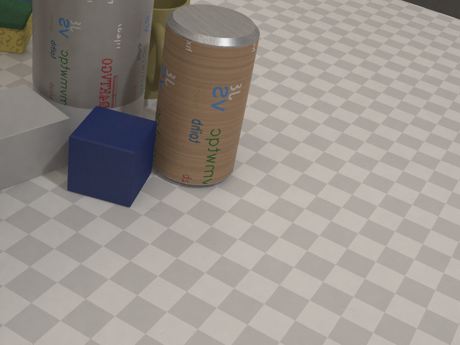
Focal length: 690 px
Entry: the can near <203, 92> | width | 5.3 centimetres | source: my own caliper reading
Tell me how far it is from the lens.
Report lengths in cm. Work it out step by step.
Physical size ~ 5.3 cm (your figure)
Edge pixels: (158, 87), (246, 103)
Size in the image = sqrt((246 - 158)**2 + (103 - 87)**2) = 89 px
Distance from the camera = focal length * physical size / size in the image = 690 * 5.3 / 89 = 41.1 cm
